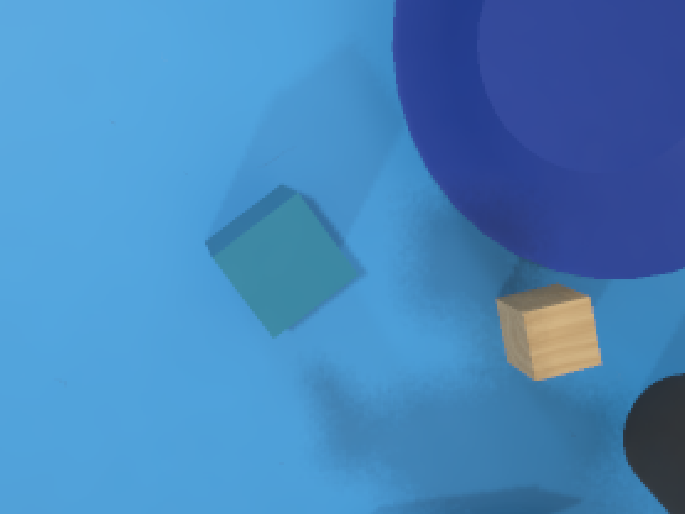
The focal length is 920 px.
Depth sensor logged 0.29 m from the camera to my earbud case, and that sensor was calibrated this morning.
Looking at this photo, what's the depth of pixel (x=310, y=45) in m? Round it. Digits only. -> 0.35
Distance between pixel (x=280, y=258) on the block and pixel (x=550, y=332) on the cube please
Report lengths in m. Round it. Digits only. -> 0.11
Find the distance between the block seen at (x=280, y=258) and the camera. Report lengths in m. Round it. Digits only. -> 0.32
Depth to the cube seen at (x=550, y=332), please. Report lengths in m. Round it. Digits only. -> 0.36
